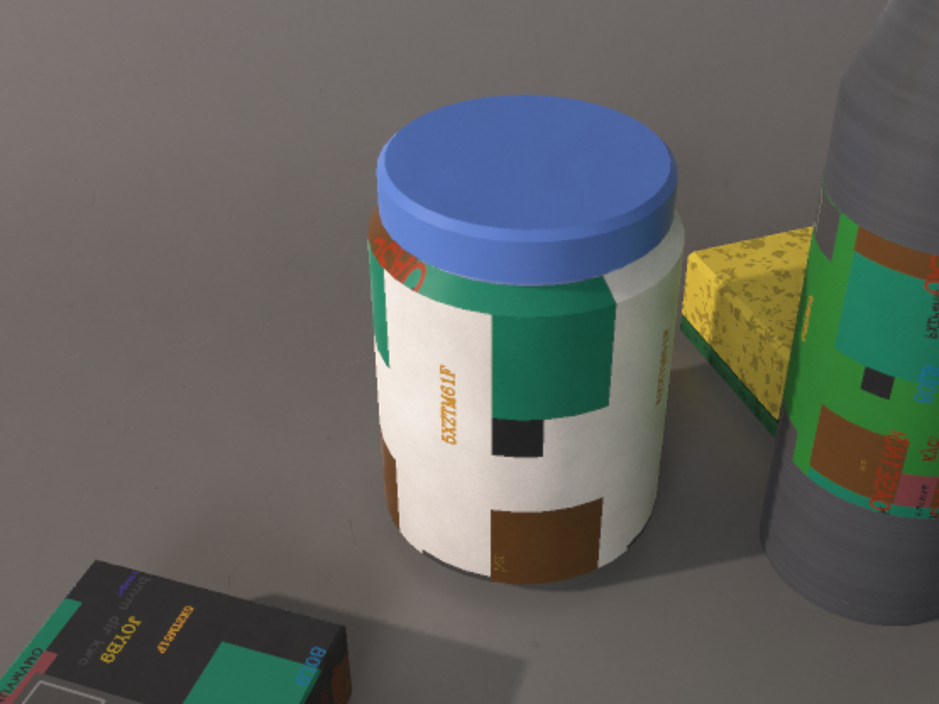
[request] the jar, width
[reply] I'd say 8 centimetres.
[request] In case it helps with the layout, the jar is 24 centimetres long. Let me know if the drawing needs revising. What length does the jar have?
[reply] It's 24 centimetres long.
